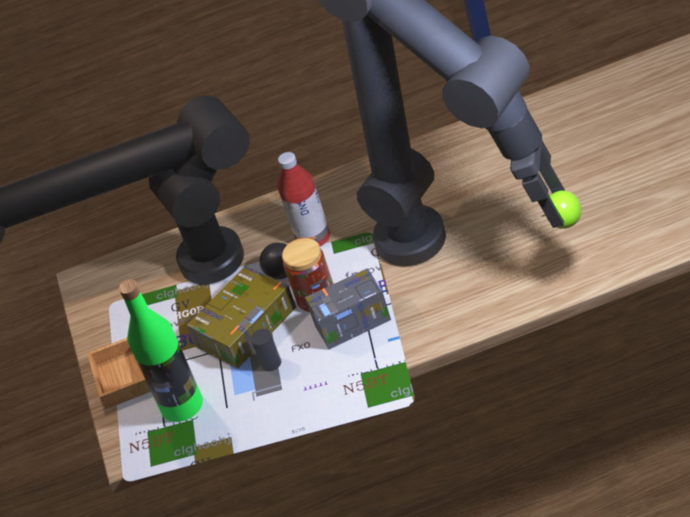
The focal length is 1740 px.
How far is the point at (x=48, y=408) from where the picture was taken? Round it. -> 4 m.
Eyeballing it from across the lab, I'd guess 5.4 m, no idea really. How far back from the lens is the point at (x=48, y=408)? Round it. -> 4 m.
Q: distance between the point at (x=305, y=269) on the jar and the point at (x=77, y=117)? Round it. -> 1.9 m.
